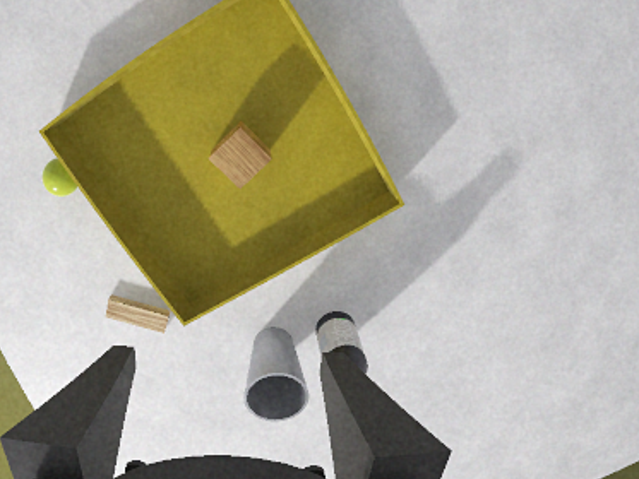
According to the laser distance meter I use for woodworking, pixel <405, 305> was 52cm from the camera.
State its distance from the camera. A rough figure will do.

52cm

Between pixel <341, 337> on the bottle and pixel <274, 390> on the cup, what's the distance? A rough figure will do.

~9cm

